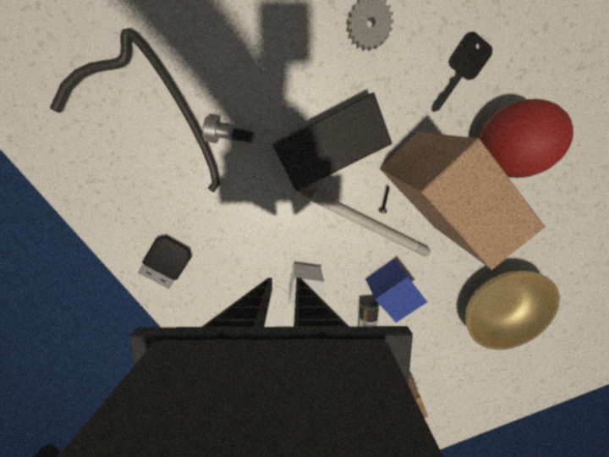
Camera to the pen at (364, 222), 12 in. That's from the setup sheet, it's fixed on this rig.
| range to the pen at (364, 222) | 12 in |
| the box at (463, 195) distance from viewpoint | 8.2 in |
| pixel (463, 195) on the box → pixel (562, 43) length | 7.8 in |
